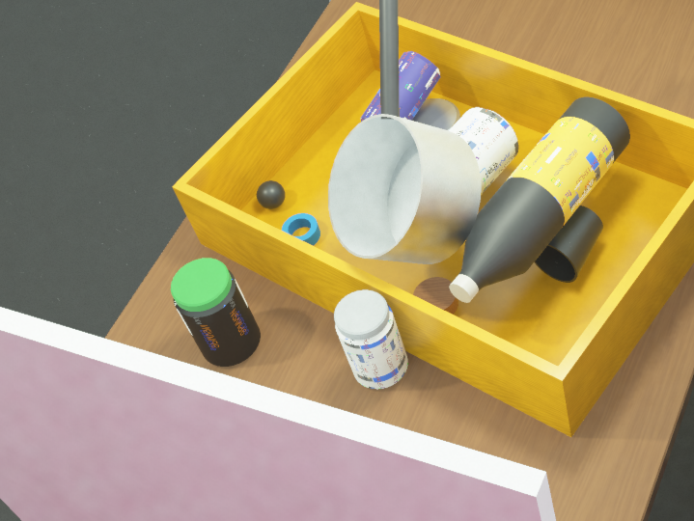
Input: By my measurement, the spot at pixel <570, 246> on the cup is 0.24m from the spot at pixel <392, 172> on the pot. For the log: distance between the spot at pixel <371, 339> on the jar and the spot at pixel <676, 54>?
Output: 0.66m
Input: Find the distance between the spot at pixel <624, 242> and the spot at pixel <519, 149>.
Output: 0.22m
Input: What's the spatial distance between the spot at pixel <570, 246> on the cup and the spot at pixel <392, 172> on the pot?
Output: 0.24m
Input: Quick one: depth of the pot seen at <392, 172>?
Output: 1.5m
